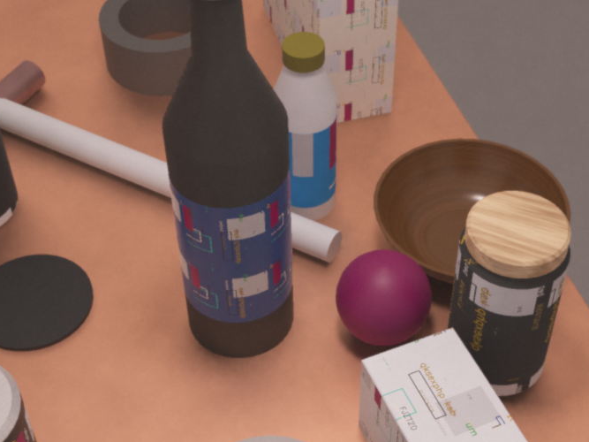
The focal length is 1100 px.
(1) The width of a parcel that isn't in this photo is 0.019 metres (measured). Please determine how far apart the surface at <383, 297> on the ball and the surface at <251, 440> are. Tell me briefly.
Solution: Around 0.128 metres.
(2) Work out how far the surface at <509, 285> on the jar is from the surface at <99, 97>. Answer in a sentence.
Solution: It comes to 0.457 metres.
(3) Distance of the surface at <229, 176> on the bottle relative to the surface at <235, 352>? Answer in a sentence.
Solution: I'd say 0.17 metres.
